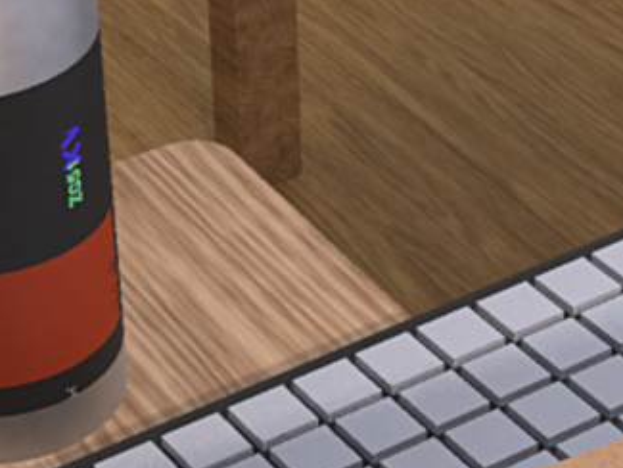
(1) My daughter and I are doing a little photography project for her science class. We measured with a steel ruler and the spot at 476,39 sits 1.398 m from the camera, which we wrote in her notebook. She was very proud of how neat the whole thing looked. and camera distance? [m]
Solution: From what you told me, 1.398 m.
